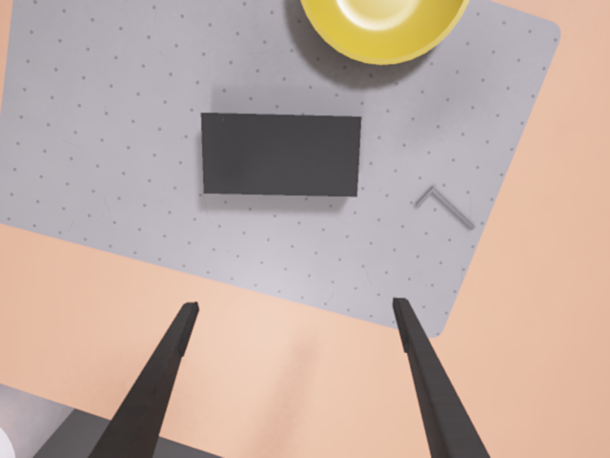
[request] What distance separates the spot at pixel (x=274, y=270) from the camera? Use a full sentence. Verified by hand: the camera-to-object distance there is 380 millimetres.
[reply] The distance from the camera to the spot at pixel (x=274, y=270) is 380 millimetres.
